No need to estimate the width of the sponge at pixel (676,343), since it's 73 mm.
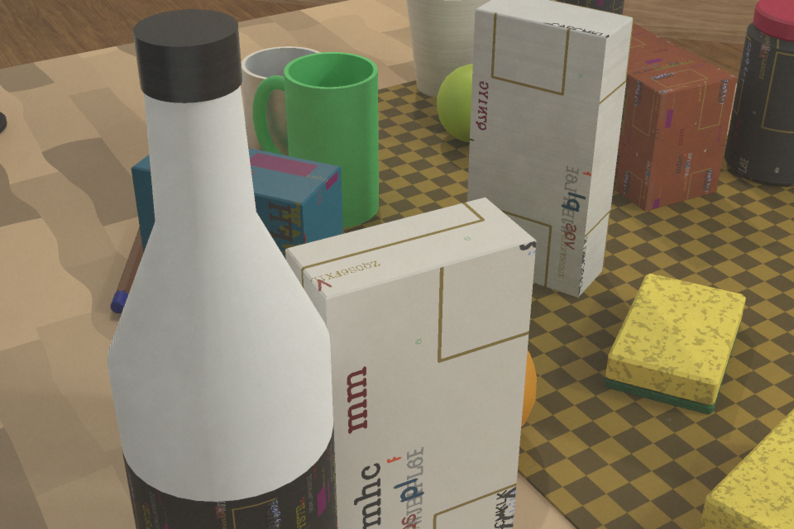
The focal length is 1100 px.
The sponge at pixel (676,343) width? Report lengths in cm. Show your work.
True span = 7.3 cm, as given
There's nothing to calculate: the width is 7.3 cm.
